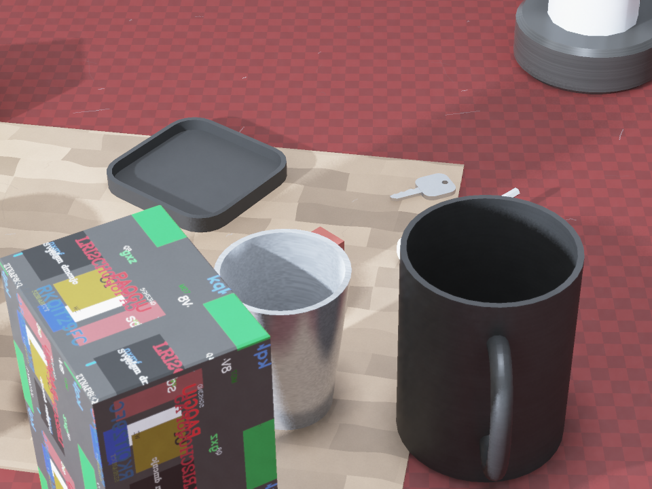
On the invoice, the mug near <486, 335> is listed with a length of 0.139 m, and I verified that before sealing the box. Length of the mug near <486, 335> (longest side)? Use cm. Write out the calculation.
Physical size ~ 13.9 cm (as stated)
There's nothing to calculate: the length is 13.9 cm.
